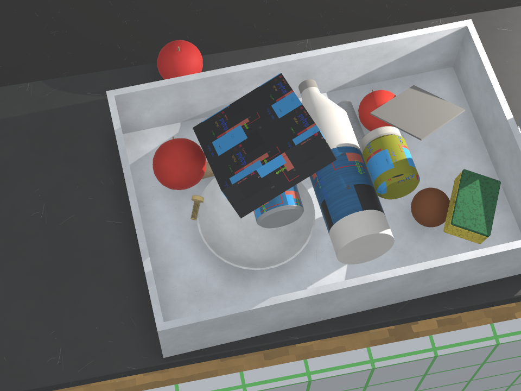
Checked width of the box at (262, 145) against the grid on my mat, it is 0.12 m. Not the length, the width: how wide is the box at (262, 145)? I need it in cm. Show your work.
Physical size = 12.0 cm, as given
Answer: 12.0 cm
